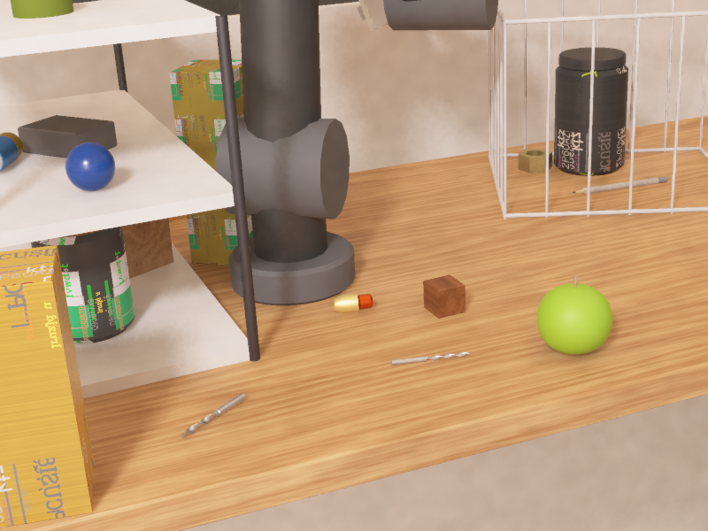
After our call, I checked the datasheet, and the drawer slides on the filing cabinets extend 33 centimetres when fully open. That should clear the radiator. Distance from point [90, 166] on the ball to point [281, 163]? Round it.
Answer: ~19 centimetres
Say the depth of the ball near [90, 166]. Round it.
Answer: ~84 centimetres
